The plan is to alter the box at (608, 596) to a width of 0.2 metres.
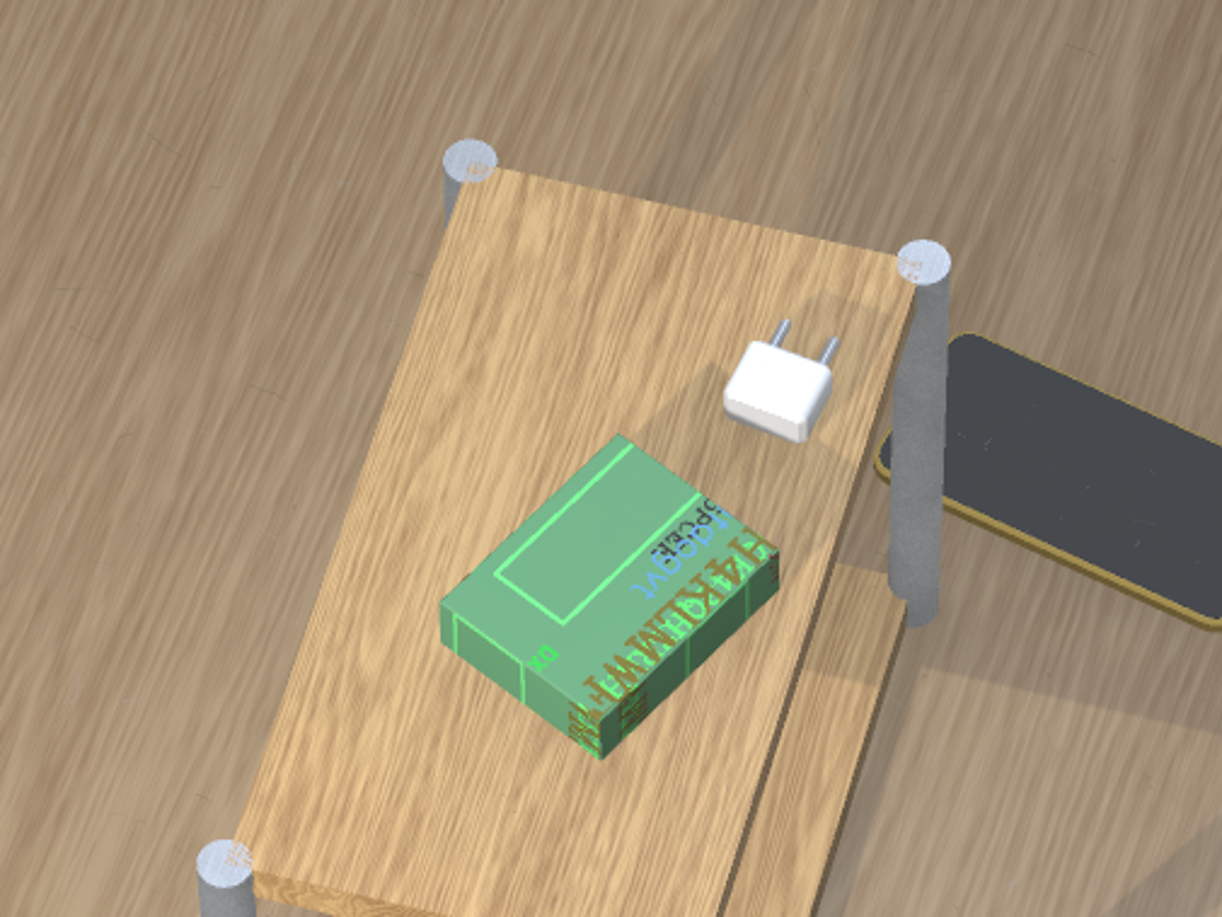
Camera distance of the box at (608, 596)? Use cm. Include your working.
Physical size ≈ 10.1 cm
Endpoints: (509, 692), (710, 498)
Size in the image = √((710 - 509)² + (692 - 498)²) = 279 px
Focal length ≈ 10750 px
Distance = focal length × physical size / size in the image = 10750 × 10.1 / 279 = 389.2 cm
